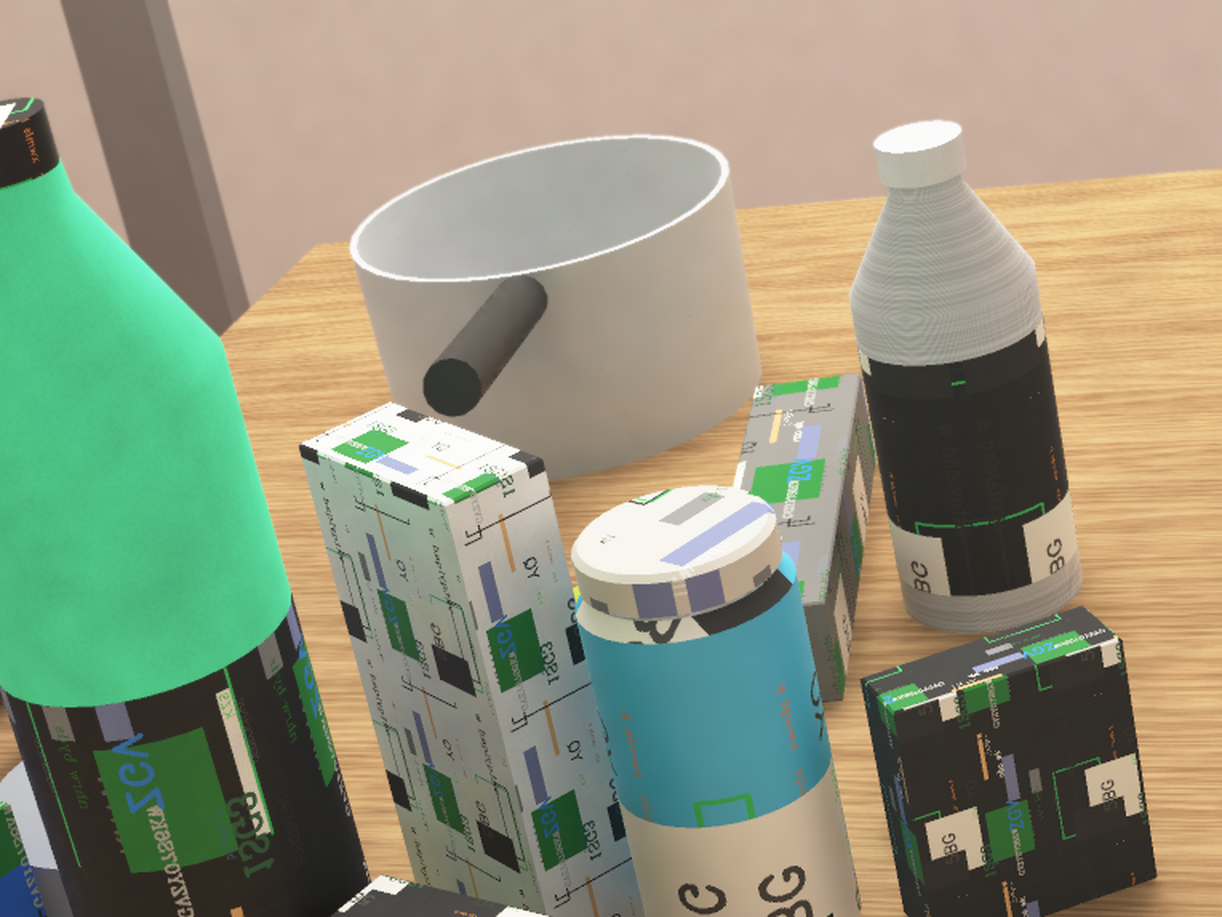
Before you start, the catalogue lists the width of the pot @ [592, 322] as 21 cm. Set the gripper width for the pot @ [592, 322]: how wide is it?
21 cm
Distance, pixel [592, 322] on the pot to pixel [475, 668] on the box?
About 49.7 cm
